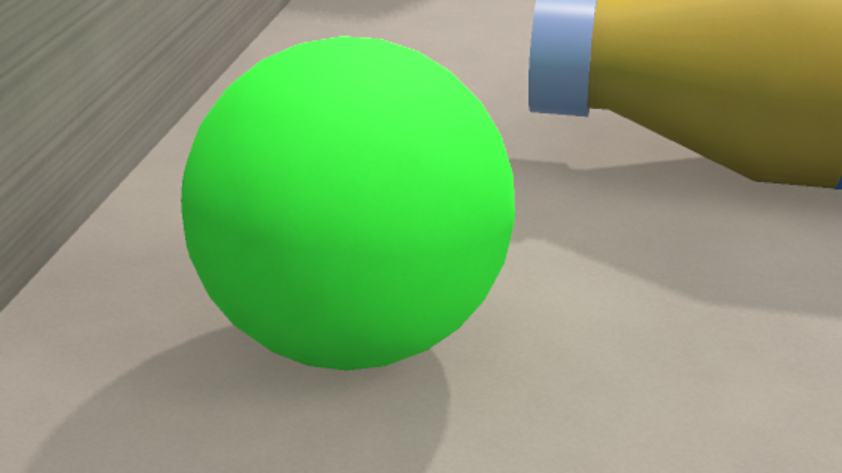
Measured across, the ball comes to 5.4 centimetres.
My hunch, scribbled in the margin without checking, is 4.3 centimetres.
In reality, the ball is 5.4 centimetres wide.
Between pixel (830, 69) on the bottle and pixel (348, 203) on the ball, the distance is 12.2 centimetres.
